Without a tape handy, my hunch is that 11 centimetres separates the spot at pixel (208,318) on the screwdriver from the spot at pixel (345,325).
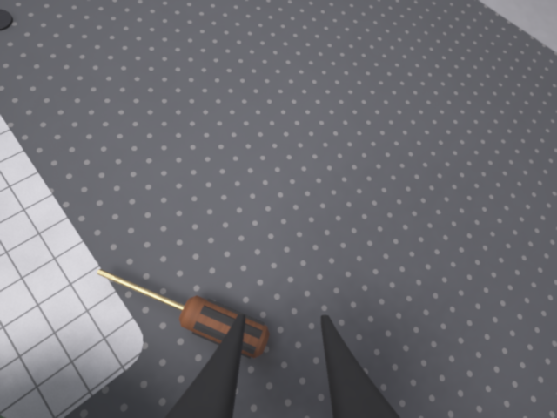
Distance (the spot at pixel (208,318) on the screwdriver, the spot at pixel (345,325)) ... 8.9 centimetres
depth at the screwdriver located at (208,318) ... 18.2 centimetres
